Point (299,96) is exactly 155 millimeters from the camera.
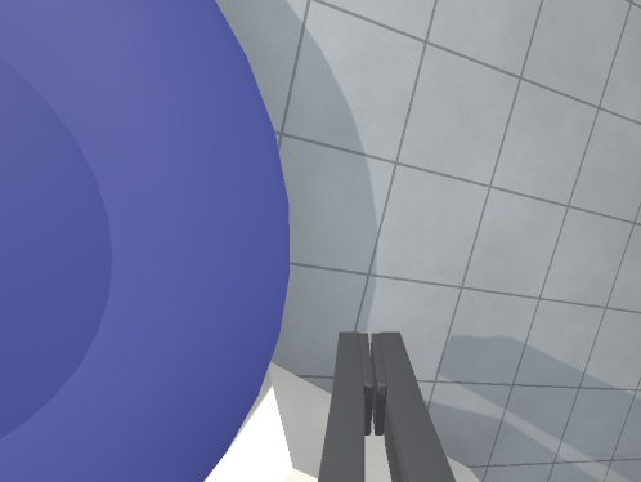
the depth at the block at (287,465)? About 123 millimeters
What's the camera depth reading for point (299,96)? 155 millimeters
